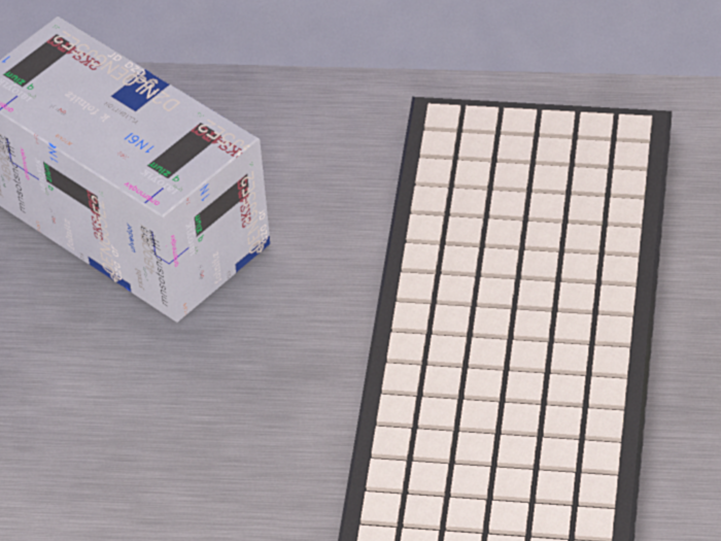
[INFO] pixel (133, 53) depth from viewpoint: 9 ft
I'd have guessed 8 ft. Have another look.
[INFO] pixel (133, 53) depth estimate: 9 ft
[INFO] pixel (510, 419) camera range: 5 ft
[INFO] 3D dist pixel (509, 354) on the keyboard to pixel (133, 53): 5 ft
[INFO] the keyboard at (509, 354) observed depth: 5 ft
